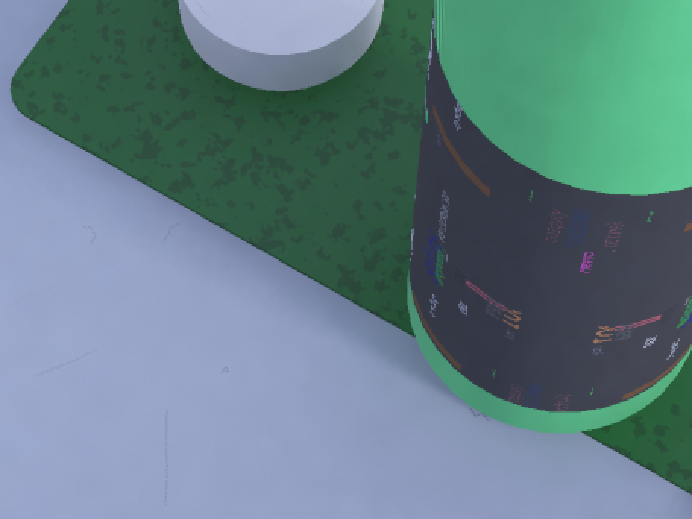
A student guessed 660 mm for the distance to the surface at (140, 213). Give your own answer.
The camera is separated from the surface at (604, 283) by 449 mm.
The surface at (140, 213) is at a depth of 555 mm.
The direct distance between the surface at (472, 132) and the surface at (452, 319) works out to 89 mm.
